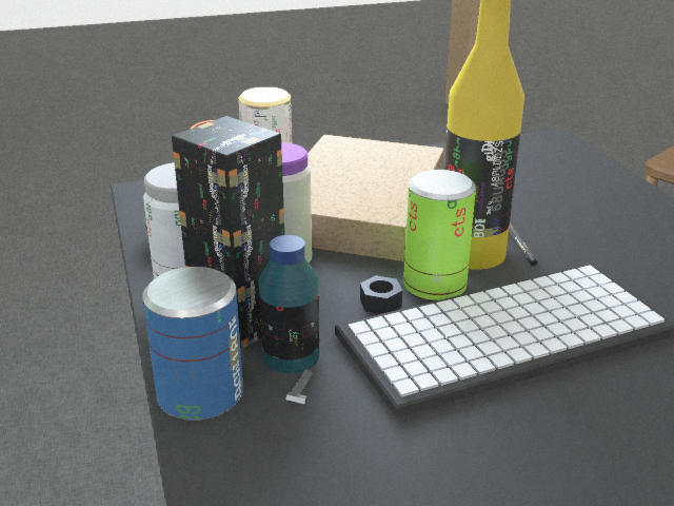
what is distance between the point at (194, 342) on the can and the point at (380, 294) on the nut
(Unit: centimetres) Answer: 23.5cm
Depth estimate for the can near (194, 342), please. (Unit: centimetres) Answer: 63cm
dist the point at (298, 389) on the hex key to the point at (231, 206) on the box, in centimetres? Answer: 16.8cm
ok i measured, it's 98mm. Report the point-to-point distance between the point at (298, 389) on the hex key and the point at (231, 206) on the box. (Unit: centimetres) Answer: 9.8cm
